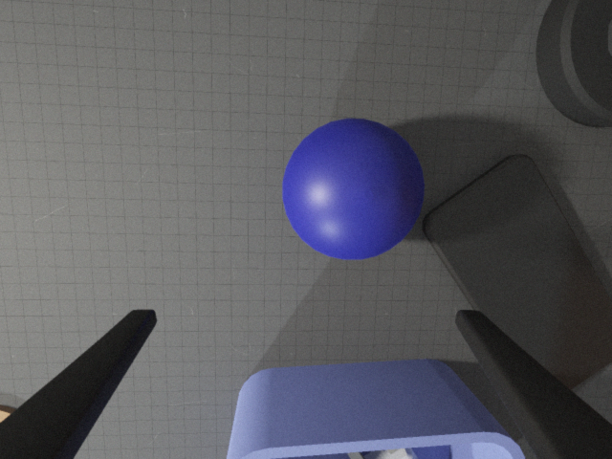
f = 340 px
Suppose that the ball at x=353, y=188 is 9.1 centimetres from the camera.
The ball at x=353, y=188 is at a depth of 9.1 centimetres.
